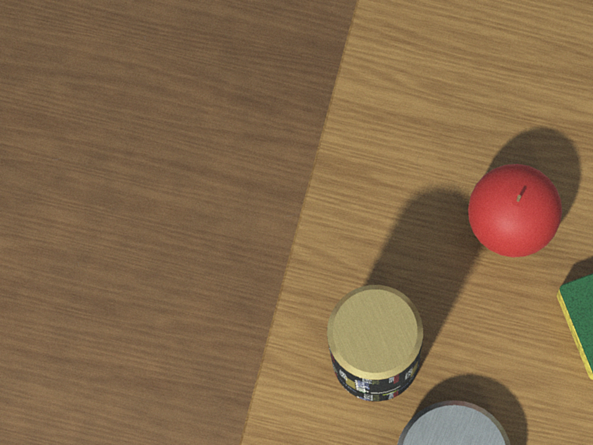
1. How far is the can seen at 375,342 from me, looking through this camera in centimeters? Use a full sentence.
Along the camera's viewing axis, the can seen at 375,342 is 117.4 cm out.
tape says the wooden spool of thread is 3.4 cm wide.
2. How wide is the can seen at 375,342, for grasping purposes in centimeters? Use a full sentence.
Width-wise, the can seen at 375,342 comes in at 6.4 cm.
